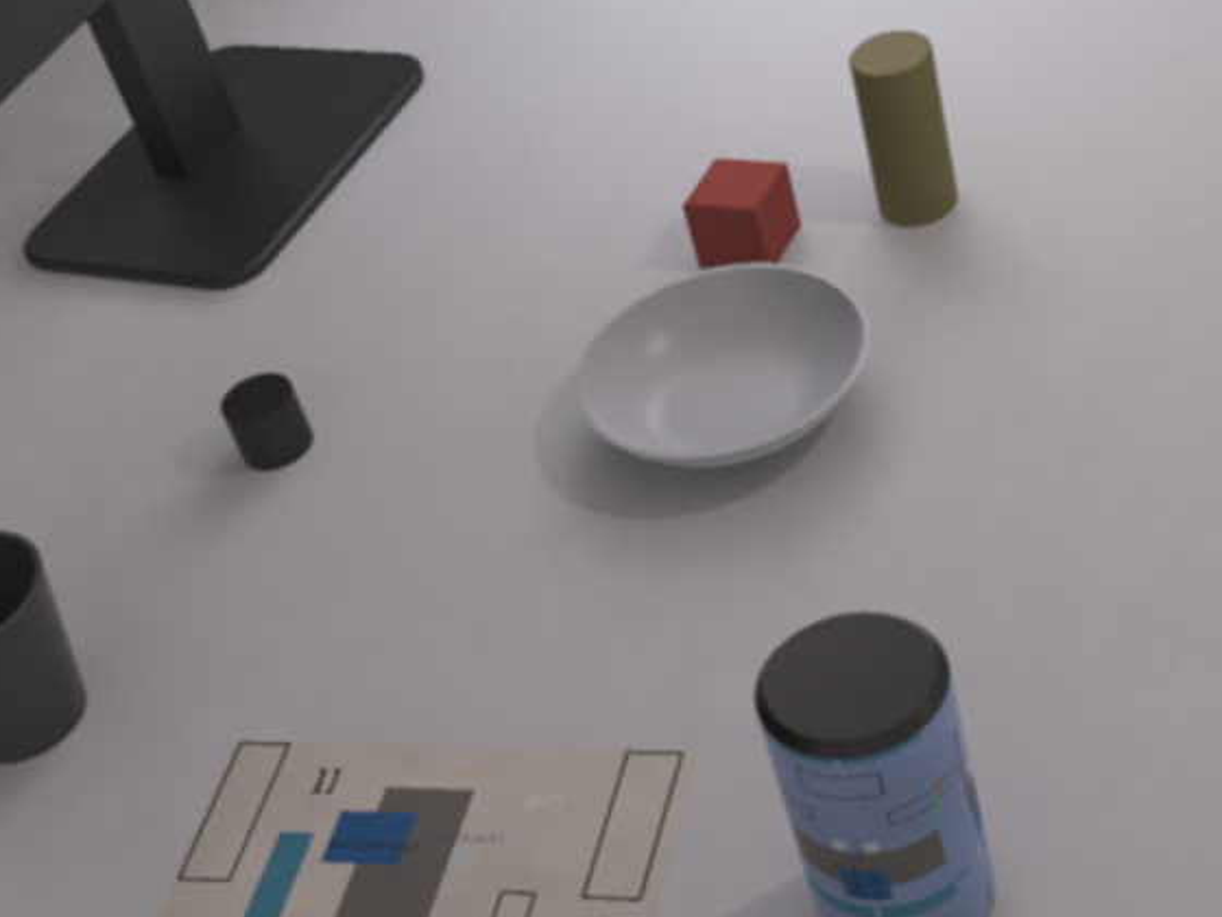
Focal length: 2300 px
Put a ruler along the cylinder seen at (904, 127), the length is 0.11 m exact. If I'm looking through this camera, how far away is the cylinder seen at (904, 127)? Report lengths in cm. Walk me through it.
Physical size: about 11.0 cm (as stated)
Endpoints: (886, 31), (920, 223)
Apparent size = sqrt((920 - 886)^2 + (223 - 31)^2) = 195 px
Depth = focal length * physical size / apparent size = 2300 * 11.0 / 195 = 129.7 cm
